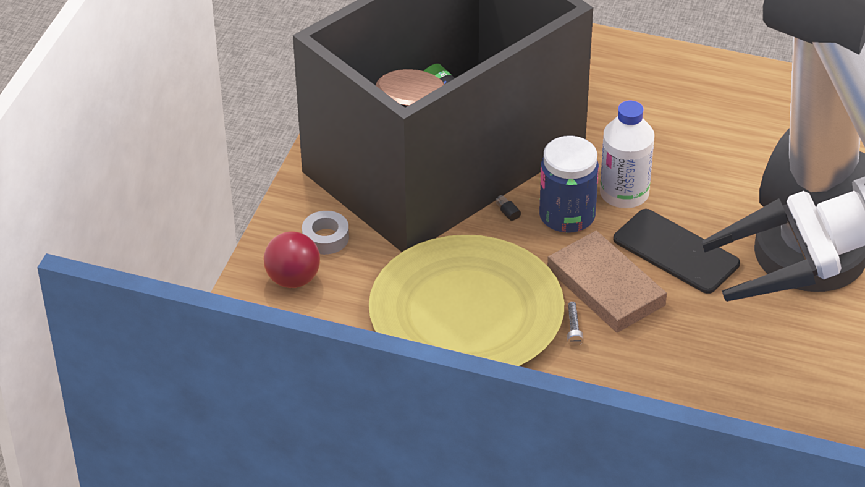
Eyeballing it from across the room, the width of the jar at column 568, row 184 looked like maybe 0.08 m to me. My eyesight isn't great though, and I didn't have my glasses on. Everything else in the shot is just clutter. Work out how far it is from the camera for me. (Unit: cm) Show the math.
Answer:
Actual size ≈ 6.7 cm
Edge pixels: (541, 183), (597, 185)
Size in pixels = √((597 - 541)² + (185 - 183)²) = 56 px
Focal length ≈ 2140 px
Depth = focal length · actual size / size in pixels = 2140 · 6.7 / 56 = 256.0 cm
